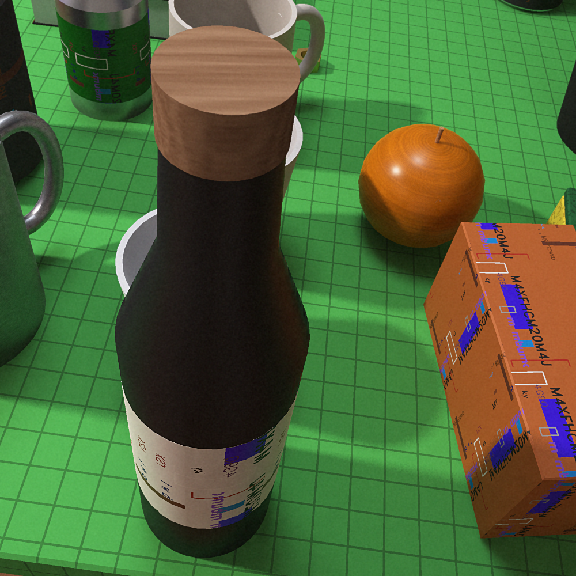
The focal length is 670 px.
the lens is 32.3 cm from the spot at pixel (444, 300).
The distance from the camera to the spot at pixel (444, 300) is 32.3 cm.
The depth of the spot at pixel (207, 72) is 11.8 cm.
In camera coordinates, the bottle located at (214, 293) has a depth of 14.9 cm.
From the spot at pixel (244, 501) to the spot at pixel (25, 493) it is 10.3 cm.
